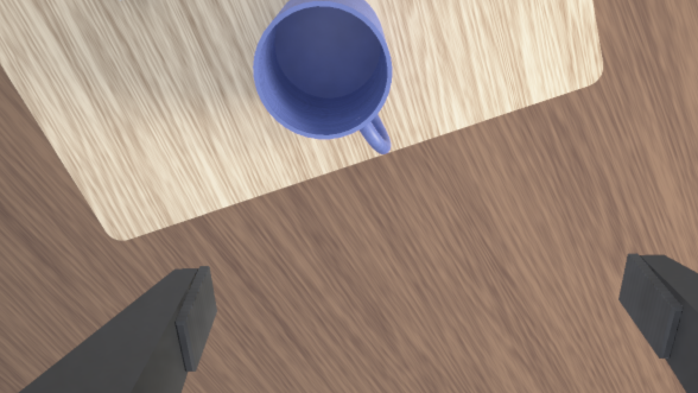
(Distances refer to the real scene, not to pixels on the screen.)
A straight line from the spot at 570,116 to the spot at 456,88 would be 100 millimeters long.
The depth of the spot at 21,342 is 571 millimeters.
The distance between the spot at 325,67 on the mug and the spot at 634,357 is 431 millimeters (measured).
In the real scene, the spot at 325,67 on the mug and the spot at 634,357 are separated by 431 millimeters, point to point.
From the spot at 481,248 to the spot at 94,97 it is 356 millimeters.
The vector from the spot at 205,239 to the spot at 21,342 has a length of 228 millimeters.
